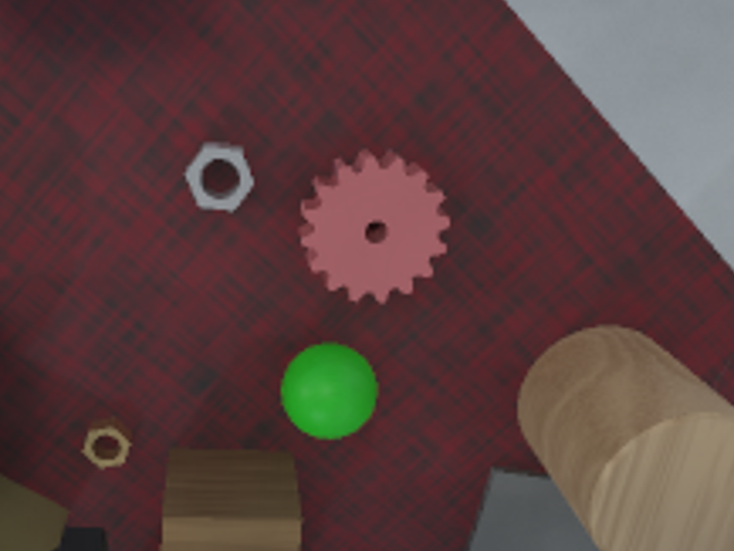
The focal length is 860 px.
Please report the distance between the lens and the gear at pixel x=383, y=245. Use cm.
23.6 centimeters.
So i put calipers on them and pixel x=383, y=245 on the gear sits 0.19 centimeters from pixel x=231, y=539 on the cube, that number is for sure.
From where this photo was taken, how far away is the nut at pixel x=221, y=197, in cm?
23.1 centimeters.
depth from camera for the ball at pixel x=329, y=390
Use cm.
23.1 centimeters.
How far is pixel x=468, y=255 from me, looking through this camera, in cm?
25.4 centimeters.
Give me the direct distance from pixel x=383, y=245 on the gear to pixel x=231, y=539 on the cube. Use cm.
About 9.1 centimeters, going by the photo. Is 0.19 centimeters a typo?
